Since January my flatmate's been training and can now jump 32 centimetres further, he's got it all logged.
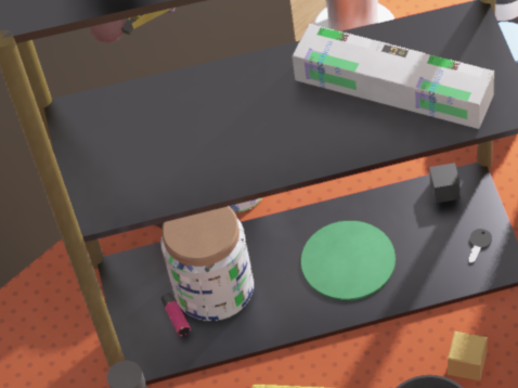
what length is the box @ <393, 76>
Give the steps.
Depth ≈ 154.4 cm
Opposite edges: (296, 49), (490, 101)
Size in pixels = √((490 - 296)² + (101 - 49)²) = 201 px
Focal length ≈ 1610 px
Real size = depth · size in pixels / focal length = 154.4 · 201 / 1610 = 19.3 cm
